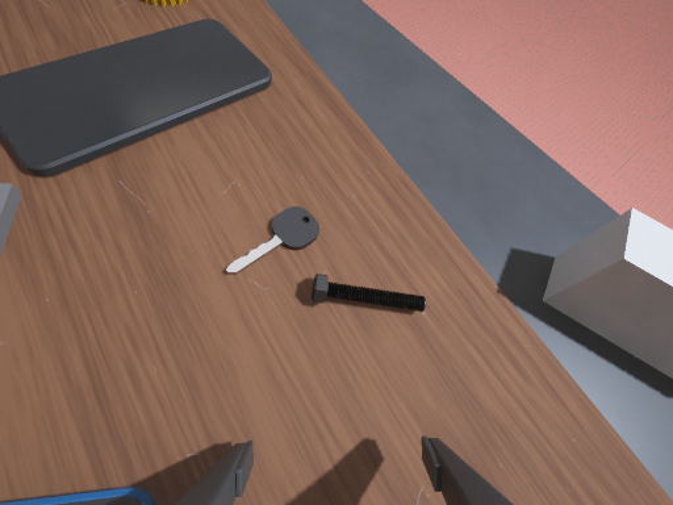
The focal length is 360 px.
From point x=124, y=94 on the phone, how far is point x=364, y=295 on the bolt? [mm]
about 171mm
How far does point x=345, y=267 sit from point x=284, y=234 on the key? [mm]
about 35mm
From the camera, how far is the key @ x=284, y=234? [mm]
about 182mm
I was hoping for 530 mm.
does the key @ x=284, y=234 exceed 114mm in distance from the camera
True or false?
true
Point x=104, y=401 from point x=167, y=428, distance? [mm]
about 26mm
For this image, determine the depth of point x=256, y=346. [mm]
about 157mm
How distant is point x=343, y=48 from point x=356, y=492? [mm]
about 279mm
